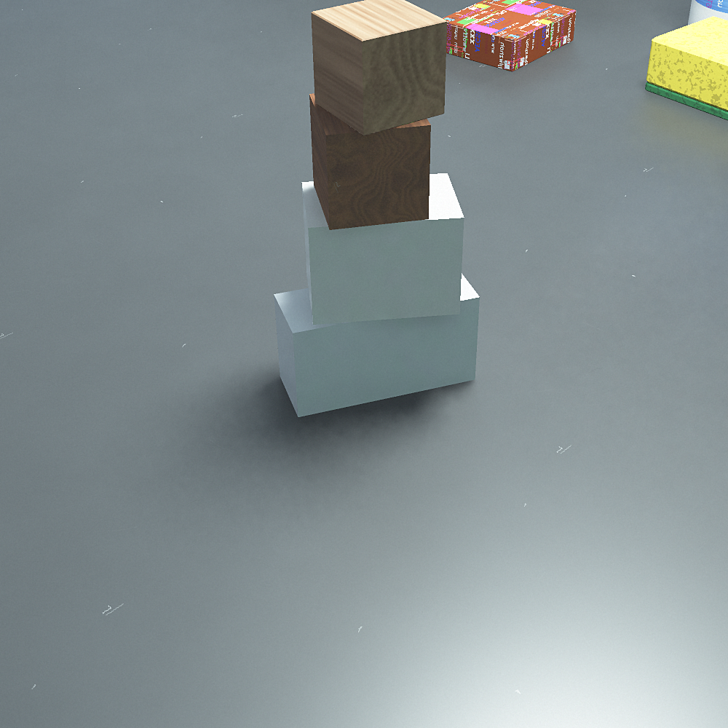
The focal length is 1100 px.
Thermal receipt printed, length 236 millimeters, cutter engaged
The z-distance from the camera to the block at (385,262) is 480 millimeters.
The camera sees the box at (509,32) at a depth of 859 millimeters.
